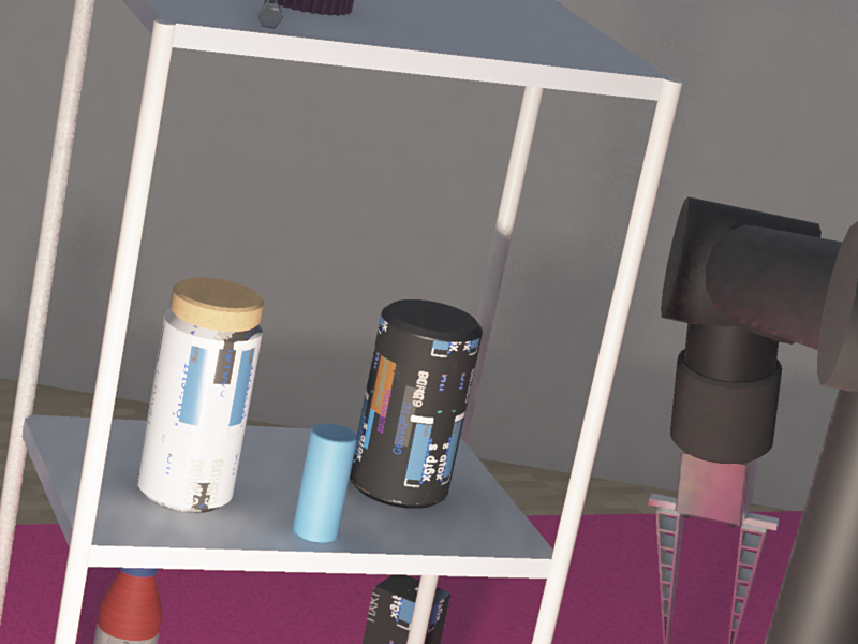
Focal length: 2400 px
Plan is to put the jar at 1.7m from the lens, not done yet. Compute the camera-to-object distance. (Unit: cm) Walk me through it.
True size ≈ 6.0 cm
Edges: (152, 387), (249, 403)
Size in the image = √((249 - 152)² + (403 - 387)²) = 98 px
Distance from the camera = focal length × true size / size in the image = 2400 × 6.0 / 98 = 146.9 cm
